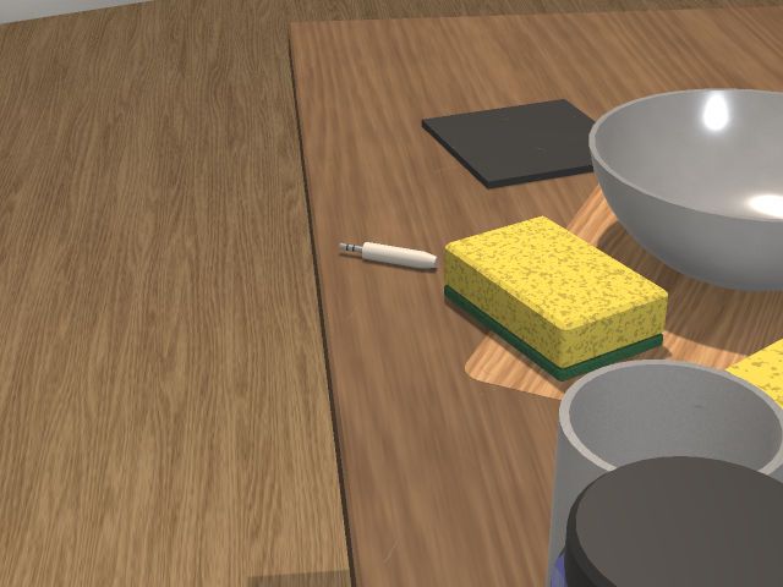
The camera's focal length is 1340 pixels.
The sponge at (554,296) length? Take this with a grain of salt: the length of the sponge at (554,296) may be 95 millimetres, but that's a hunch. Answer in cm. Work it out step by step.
Distance from the camera ≈ 62.5 cm
Opposite edges: (457, 241), (640, 352)
Size in the image = sqrt((640 - 457)^2 + (352 - 241)^2) = 214 px
Real size = distance from the camera * size in the image / focal length = 62.5 * 214 / 1340 = 10.0 cm
